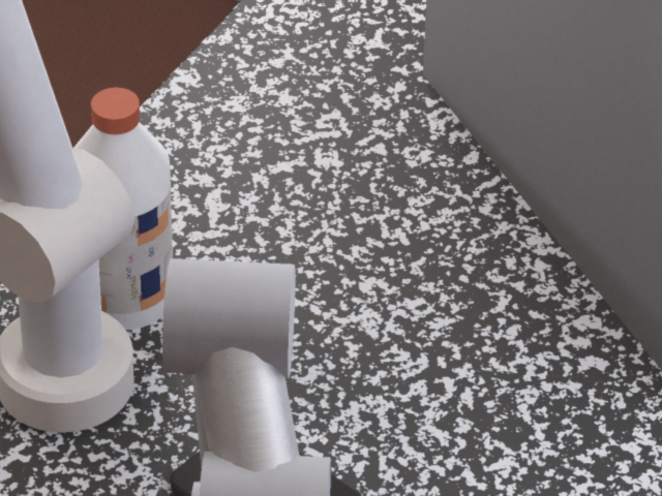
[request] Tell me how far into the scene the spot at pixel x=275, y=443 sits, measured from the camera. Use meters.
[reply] 1.48m
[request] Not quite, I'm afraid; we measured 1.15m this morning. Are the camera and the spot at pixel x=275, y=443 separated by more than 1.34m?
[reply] Nope
